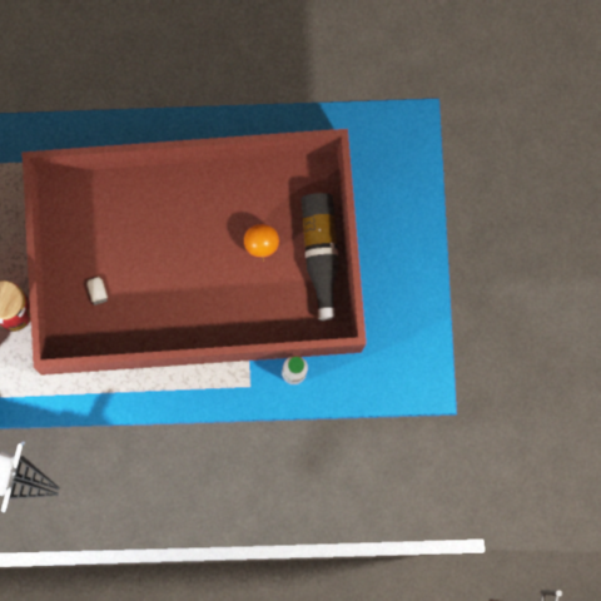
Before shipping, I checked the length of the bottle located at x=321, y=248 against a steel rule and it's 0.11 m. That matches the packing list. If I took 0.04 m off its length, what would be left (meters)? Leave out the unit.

0.07

